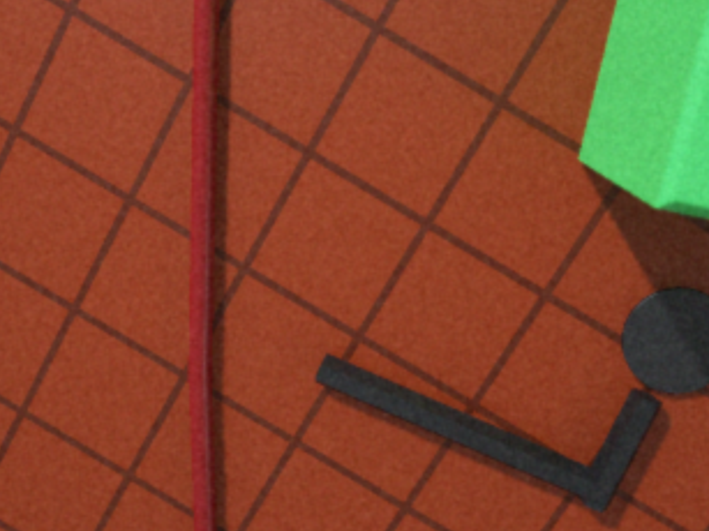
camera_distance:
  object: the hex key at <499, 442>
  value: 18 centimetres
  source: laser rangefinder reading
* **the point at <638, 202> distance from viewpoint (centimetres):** 17
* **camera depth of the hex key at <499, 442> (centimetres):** 18
